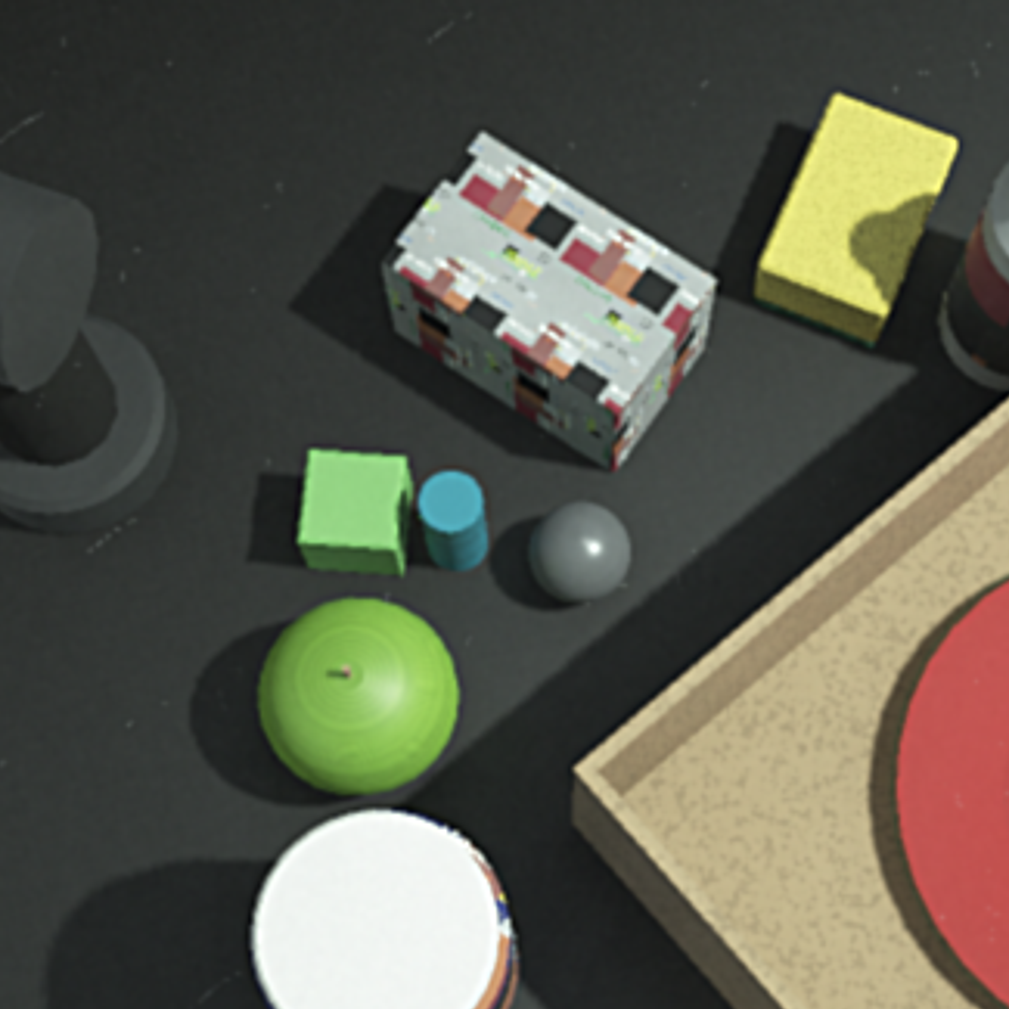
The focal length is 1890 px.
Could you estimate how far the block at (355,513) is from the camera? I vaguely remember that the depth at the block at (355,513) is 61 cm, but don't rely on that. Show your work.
Physical size: about 4.5 cm
Opposite edges: (301, 507), (409, 517)
Apparent size = sqrt((409 - 301)^2 + (517 - 507)^2) = 108 px
Distance = focal length * physical size / apparent size = 1890 * 4.5 / 108 = 78.8 cm
